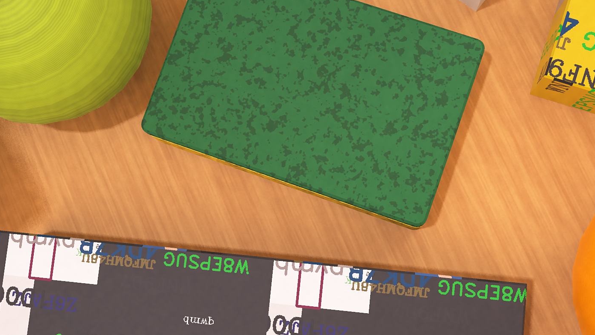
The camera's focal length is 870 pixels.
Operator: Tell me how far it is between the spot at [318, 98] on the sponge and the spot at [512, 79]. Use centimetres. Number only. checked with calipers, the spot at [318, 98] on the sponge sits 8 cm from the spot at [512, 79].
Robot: 8
